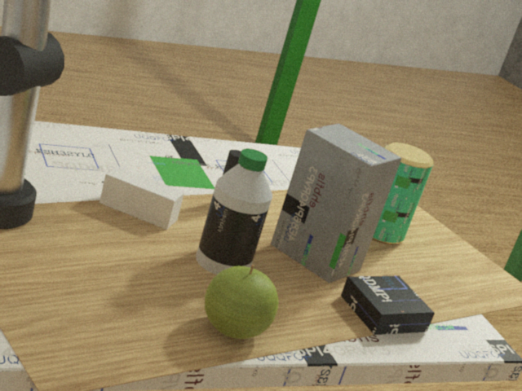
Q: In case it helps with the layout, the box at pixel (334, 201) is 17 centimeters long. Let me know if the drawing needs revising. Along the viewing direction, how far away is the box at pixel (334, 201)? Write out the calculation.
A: Actual span ≈ 17.0 cm, as given
Edge pixels: (307, 269), (357, 133)
Span in the image = sqrt((357 - 307)^2 + (269 - 133)^2) = 145 px
Focal length ≈ 910 px
Distance from the camera = focal length * actual span / span in the image = 910 * 17.0 / 145 = 106.7 cm
